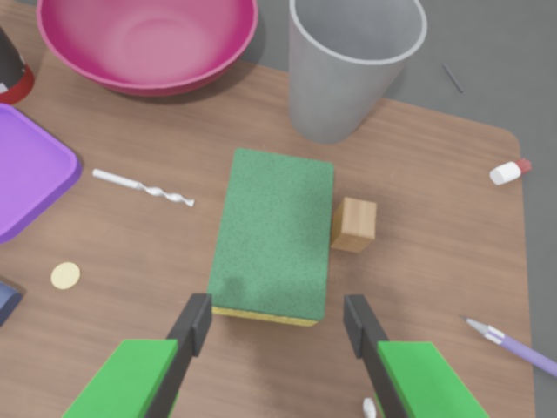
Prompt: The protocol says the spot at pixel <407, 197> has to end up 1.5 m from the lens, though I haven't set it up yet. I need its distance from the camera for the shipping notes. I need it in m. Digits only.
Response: 0.306

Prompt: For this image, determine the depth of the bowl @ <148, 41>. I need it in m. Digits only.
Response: 0.337

